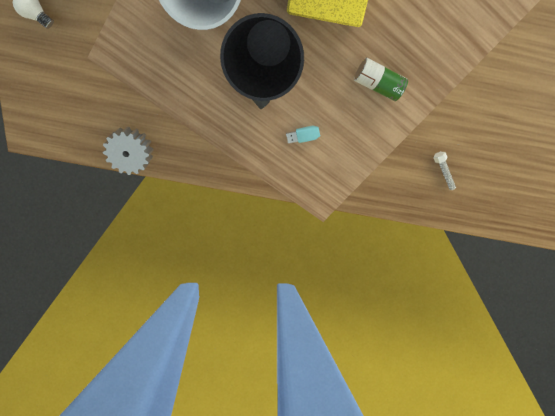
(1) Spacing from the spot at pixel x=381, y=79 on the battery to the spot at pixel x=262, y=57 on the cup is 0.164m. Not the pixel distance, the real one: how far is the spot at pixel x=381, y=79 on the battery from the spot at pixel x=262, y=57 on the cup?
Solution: 0.164m
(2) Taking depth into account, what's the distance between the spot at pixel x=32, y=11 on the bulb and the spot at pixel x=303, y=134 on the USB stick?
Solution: 0.393m
